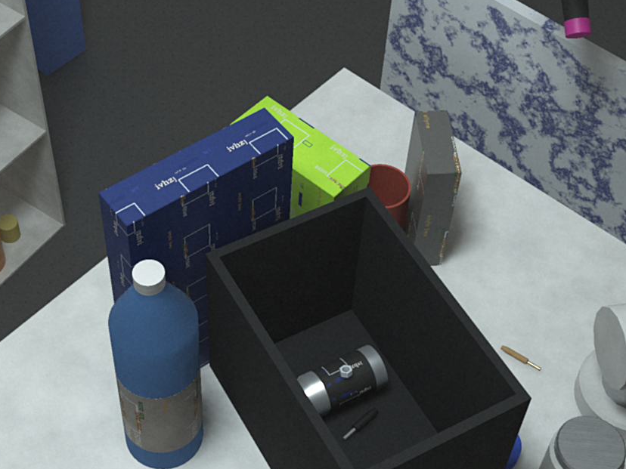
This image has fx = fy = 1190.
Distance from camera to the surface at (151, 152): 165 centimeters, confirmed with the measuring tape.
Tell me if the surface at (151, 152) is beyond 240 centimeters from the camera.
no
